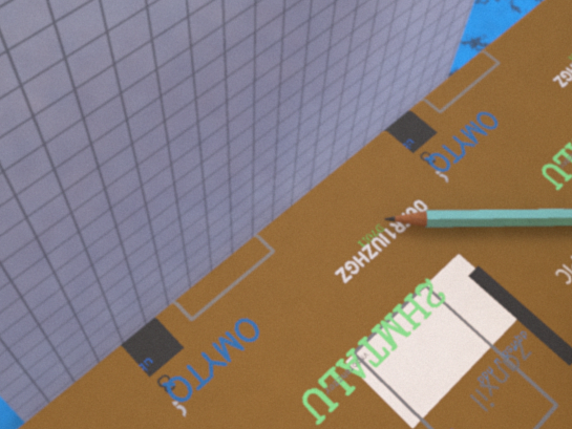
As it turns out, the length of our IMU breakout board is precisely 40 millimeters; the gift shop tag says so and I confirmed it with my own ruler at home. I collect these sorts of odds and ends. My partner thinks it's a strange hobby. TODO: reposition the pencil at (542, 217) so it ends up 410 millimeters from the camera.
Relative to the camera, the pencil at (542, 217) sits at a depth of 340 millimeters.
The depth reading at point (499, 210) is 341 millimeters.
